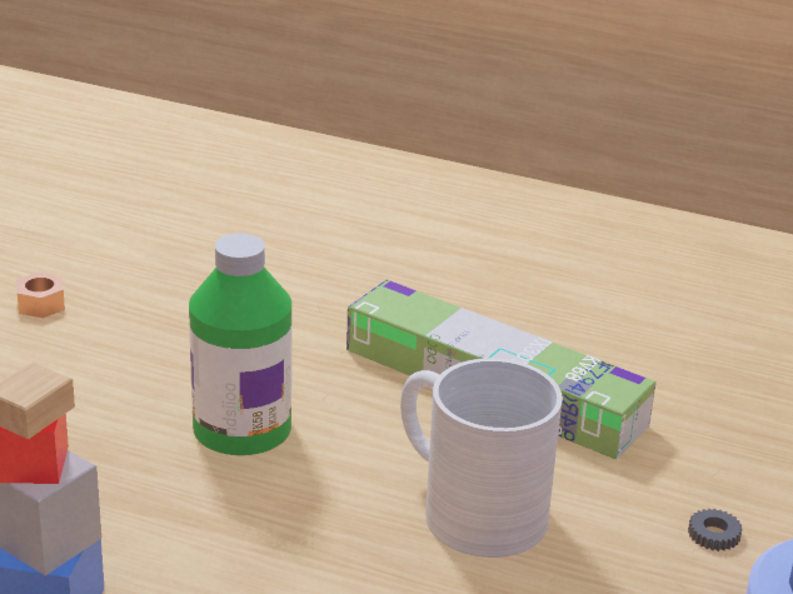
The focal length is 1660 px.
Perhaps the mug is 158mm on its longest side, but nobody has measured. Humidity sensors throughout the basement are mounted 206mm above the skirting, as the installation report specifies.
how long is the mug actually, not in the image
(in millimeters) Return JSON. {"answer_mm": 116}
